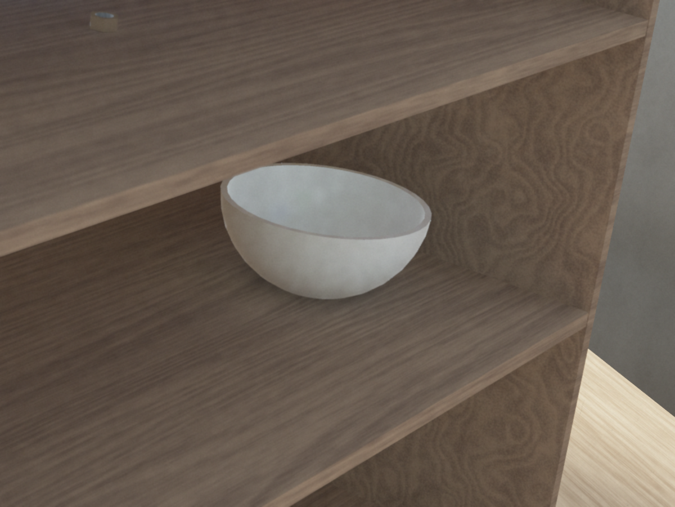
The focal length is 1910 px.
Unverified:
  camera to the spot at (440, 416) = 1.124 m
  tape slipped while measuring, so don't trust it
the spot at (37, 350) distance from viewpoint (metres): 0.754
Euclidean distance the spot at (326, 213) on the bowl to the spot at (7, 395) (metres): 0.225
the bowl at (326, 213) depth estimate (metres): 0.891
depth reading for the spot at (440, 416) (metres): 0.932
